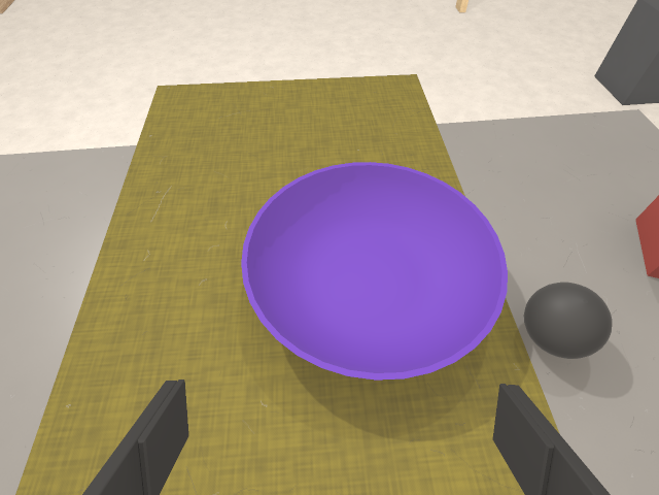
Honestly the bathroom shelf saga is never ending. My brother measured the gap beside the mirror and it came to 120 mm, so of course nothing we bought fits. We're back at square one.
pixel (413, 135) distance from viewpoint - 332 mm
